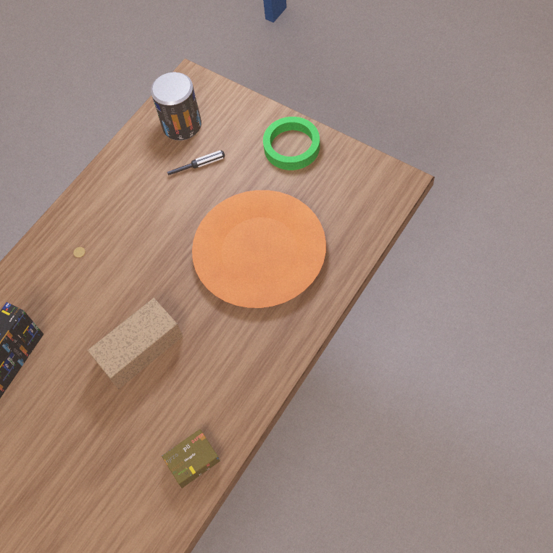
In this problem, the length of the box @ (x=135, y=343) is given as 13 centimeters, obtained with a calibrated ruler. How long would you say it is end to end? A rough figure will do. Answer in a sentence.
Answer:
The true length of the box @ (x=135, y=343), not its pixel size, is 13 centimeters.
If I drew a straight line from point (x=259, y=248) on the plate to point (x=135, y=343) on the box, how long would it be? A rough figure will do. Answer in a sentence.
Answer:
Point (x=259, y=248) on the plate and point (x=135, y=343) on the box are 26 centimeters apart.
